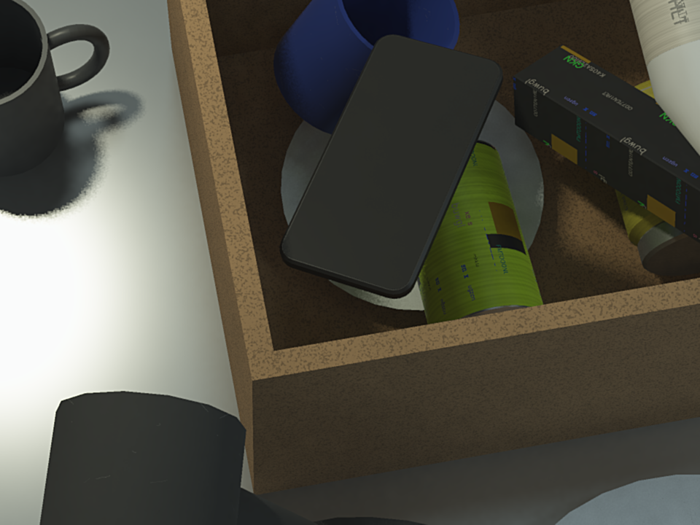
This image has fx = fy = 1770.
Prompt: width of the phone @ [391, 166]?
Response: 74 millimeters

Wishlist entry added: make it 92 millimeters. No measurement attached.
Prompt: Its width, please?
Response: 74 millimeters

